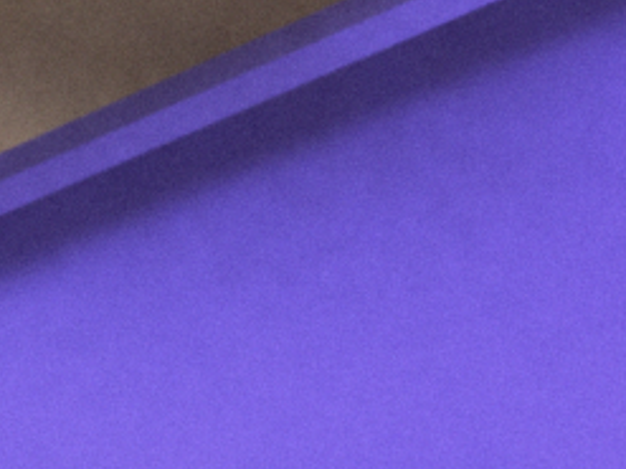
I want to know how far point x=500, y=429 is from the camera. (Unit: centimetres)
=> 10.1 cm.
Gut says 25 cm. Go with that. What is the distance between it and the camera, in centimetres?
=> 10.1 cm.
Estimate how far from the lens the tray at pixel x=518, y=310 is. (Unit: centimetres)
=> 9.6 cm.
